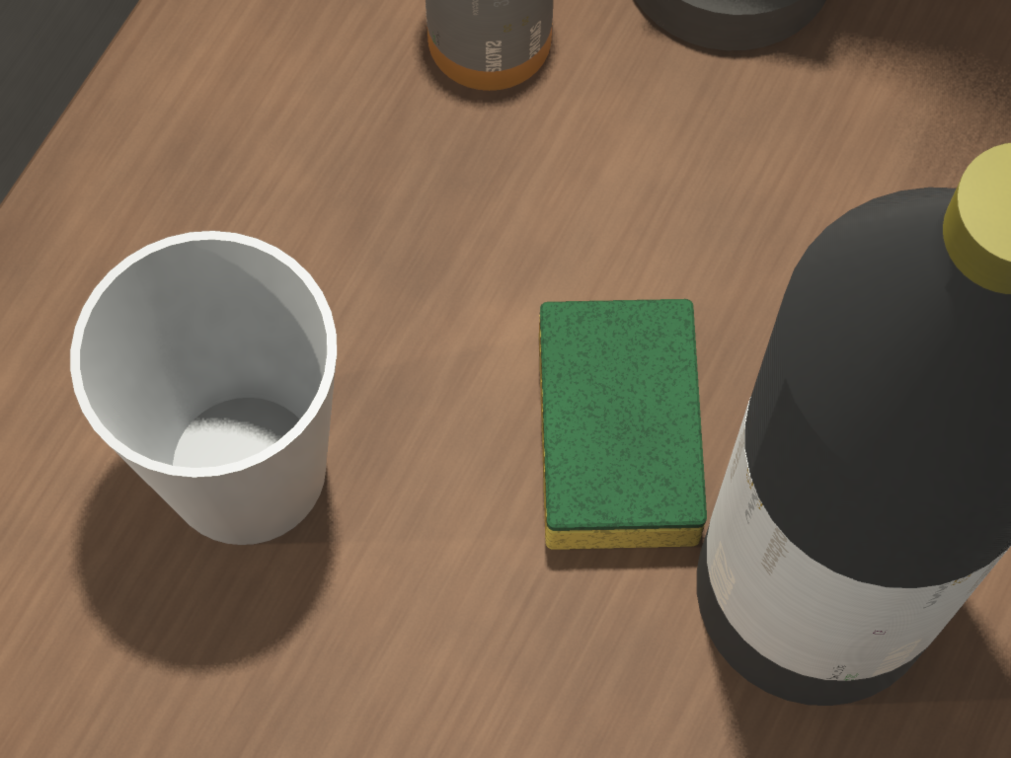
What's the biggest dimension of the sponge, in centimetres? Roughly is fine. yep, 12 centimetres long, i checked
12

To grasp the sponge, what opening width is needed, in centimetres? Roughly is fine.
8

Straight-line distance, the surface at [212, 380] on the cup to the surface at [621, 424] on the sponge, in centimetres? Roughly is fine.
20

